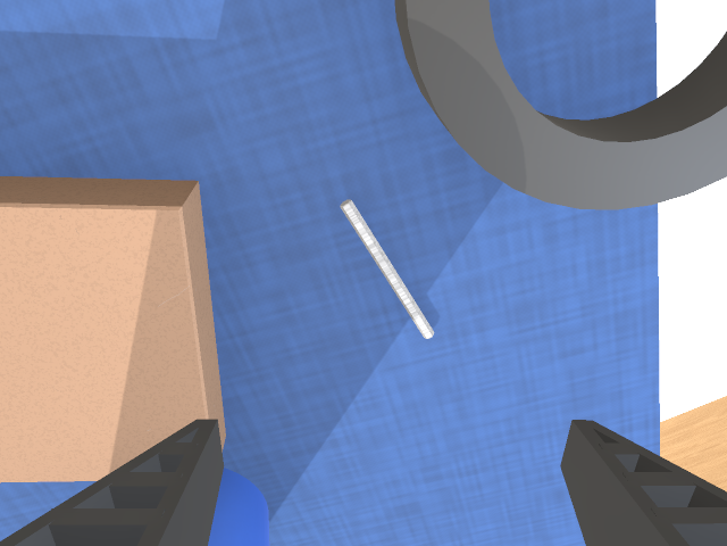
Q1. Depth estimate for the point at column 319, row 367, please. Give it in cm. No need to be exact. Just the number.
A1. 19

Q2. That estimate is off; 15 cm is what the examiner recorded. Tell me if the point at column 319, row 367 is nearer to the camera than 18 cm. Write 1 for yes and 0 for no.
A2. 1

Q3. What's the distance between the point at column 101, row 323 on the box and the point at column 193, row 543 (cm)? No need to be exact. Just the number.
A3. 6

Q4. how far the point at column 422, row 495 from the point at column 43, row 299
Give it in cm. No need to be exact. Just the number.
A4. 13

